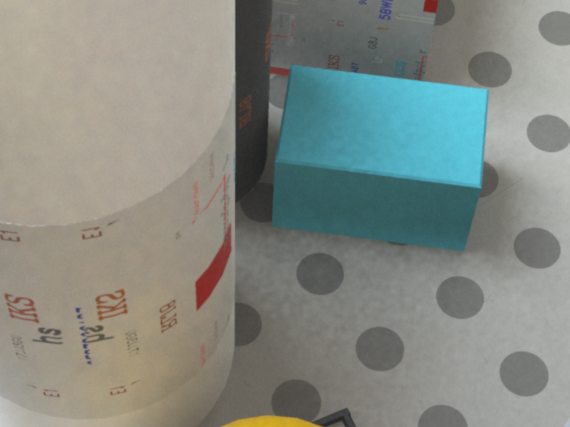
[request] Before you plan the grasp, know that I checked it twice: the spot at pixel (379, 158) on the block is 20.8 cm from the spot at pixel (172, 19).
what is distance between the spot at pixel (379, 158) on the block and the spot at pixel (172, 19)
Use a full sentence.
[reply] The 3D distance between the spot at pixel (379, 158) on the block and the spot at pixel (172, 19) comes to 20.8 cm.
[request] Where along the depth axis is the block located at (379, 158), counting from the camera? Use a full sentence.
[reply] The camera is separated from the block located at (379, 158) by 51.7 cm.
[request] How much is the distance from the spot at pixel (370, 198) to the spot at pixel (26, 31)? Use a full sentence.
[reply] The spot at pixel (370, 198) and the spot at pixel (26, 31) are 24.7 cm apart.
